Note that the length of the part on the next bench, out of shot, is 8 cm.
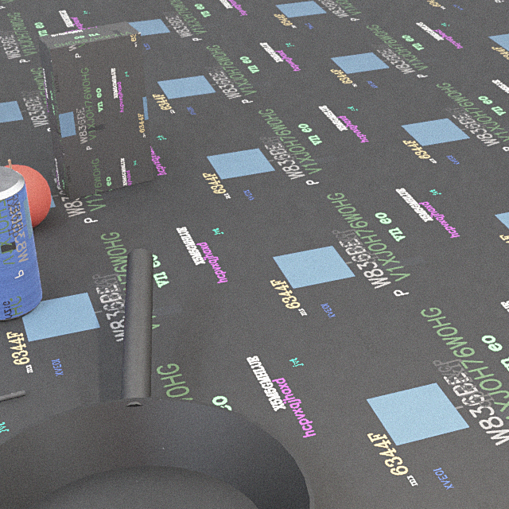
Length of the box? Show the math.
Depth ≈ 118.7 cm
Opposite edges: (88, 28), (110, 190)
Span in pixels = √((110 − 88)² + (190 − 28)²) = 163 px
Focal length ≈ 1160 px
Actual span = depth × span in pixels / focal length = 118.7 × 163 / 1160 = 16.7 cm
